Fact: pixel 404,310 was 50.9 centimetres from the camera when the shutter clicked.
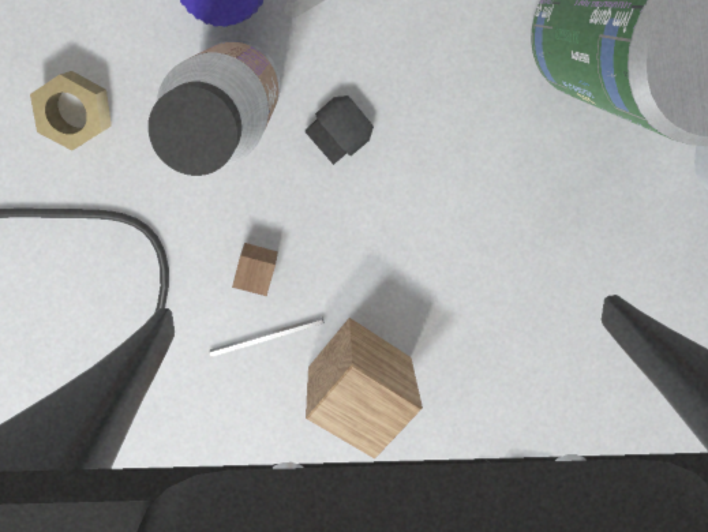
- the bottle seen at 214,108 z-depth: 28.4 centimetres.
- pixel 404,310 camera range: 50.9 centimetres.
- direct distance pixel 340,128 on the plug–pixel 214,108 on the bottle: 16.5 centimetres.
